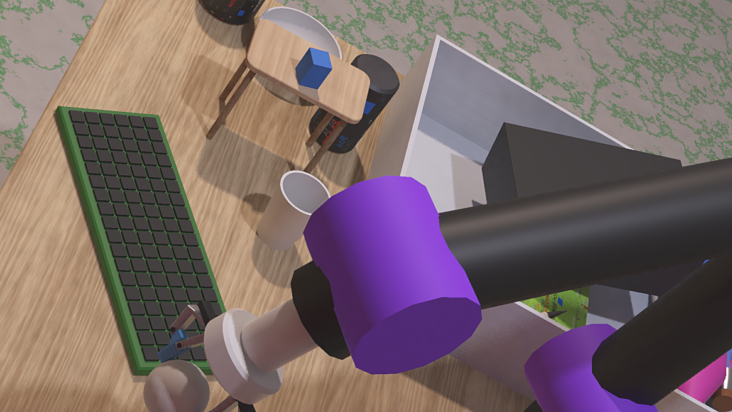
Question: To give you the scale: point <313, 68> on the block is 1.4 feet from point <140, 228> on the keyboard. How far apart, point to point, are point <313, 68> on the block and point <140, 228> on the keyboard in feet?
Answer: 1.4

